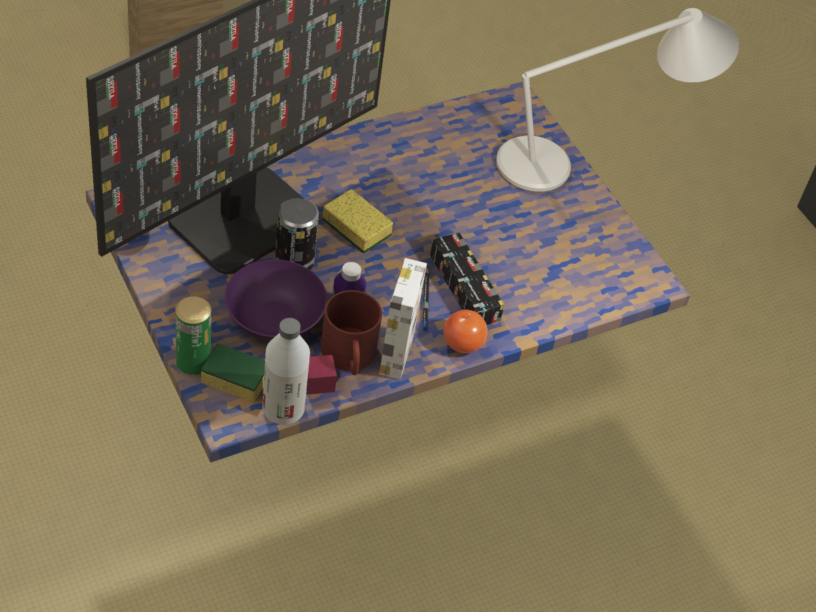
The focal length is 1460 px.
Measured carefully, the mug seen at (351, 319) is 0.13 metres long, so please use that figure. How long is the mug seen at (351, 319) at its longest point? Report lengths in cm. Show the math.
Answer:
Real size = 13.0 cm, as given
Answer: 13.0 cm
